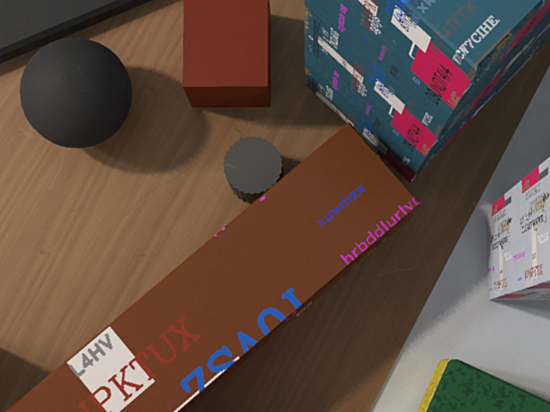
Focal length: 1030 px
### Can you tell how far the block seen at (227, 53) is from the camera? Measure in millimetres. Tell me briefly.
The camera is separated from the block seen at (227, 53) by 391 mm.

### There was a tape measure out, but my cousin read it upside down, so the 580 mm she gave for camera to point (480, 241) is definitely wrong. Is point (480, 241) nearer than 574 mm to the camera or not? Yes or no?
Yes.

